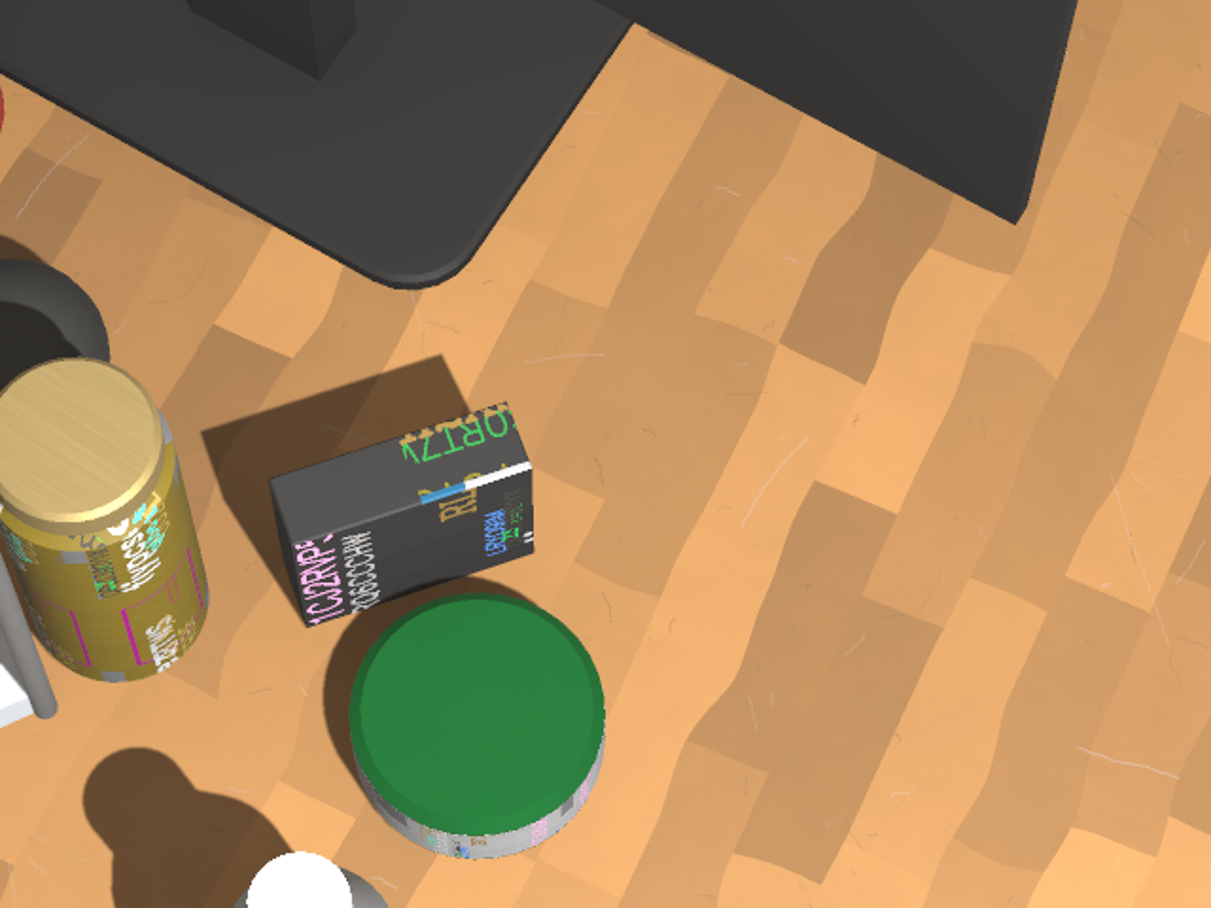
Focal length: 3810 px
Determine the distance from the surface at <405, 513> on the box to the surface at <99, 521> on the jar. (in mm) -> I'd say 118 millimetres.
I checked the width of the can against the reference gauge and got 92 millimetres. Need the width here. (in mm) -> 92 millimetres wide.
